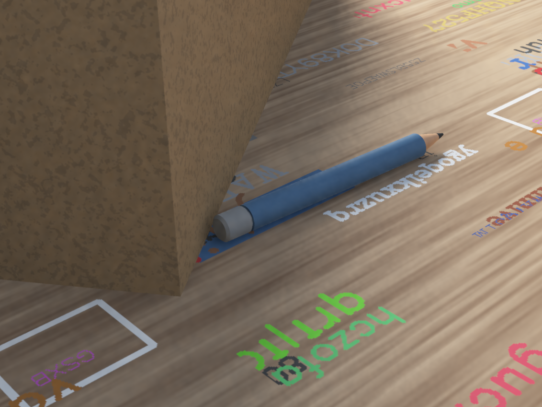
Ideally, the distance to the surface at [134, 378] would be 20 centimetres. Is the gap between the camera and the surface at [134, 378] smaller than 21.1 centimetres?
No
